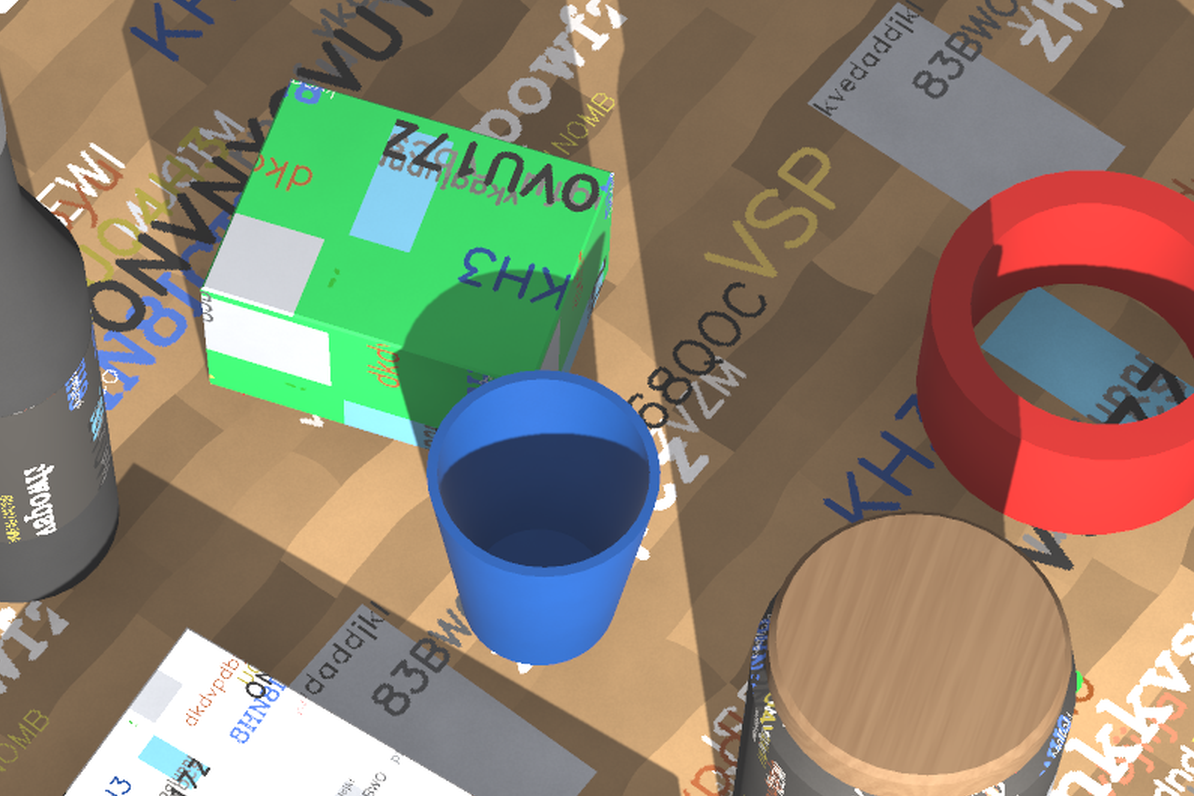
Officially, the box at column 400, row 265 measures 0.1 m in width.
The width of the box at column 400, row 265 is 0.1 m.
